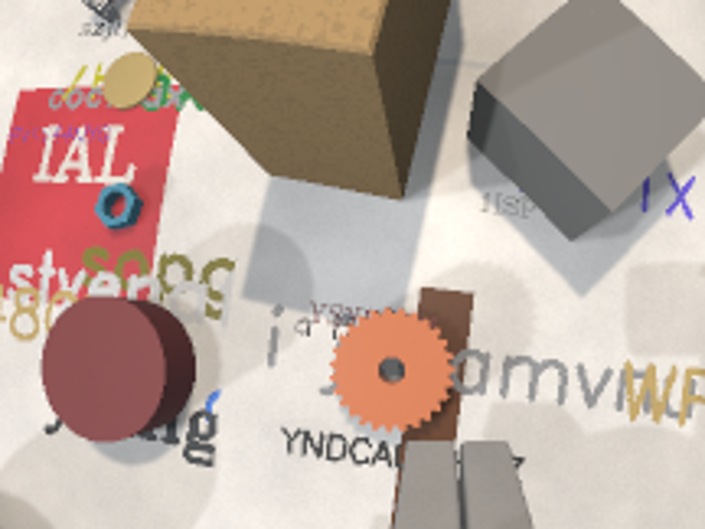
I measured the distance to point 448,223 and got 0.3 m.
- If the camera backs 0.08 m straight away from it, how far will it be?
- 0.38 m.
